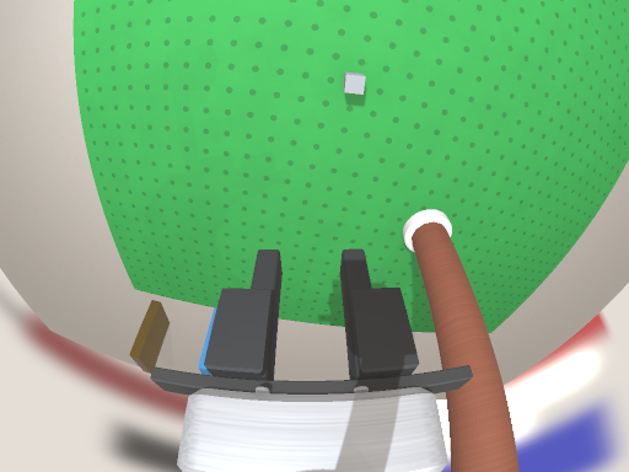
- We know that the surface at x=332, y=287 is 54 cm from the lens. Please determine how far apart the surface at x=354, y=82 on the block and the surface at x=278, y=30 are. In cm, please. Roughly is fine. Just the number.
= 11
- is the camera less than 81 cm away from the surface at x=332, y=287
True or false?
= True
